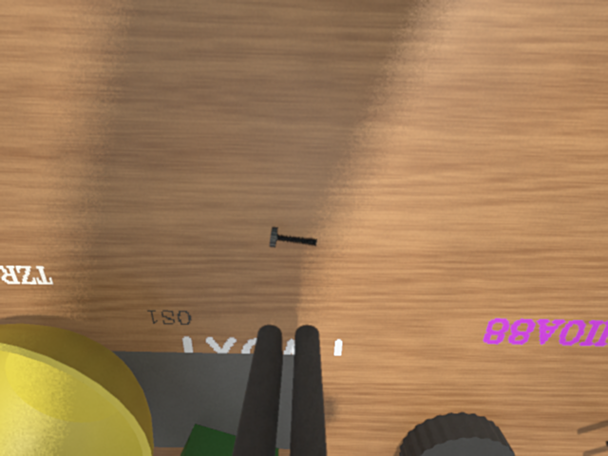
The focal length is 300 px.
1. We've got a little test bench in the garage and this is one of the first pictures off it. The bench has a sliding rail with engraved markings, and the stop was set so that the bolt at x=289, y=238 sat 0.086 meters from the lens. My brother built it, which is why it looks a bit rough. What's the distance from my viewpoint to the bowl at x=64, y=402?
0.111 meters
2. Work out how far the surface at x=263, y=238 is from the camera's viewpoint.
0.09 meters
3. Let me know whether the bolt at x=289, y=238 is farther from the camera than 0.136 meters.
no
